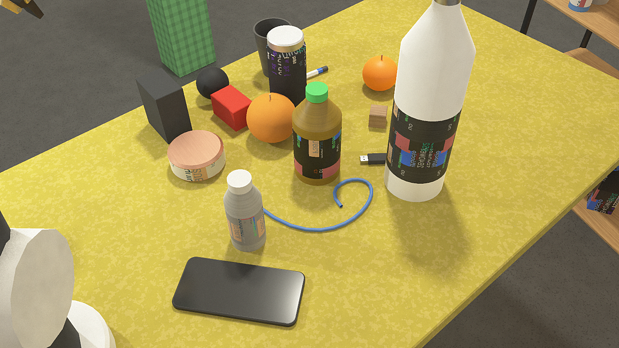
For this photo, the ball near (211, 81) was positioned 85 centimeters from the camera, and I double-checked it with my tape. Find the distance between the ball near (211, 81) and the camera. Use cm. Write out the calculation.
Depth = 85.0 cm (your figure)
Answer: 85.0 cm
